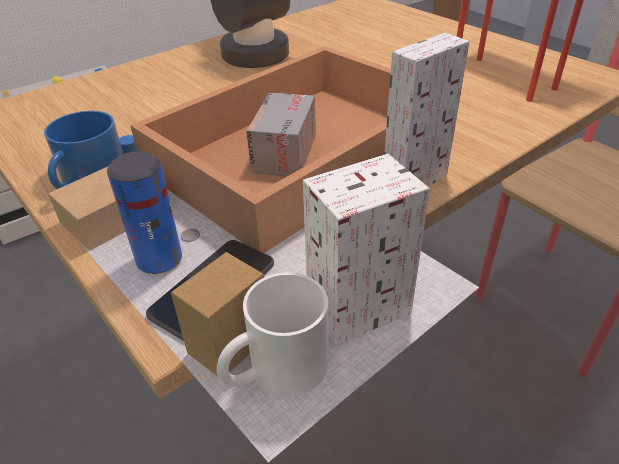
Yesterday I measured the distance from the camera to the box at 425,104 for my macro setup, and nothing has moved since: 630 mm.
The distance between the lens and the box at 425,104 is 630 mm.
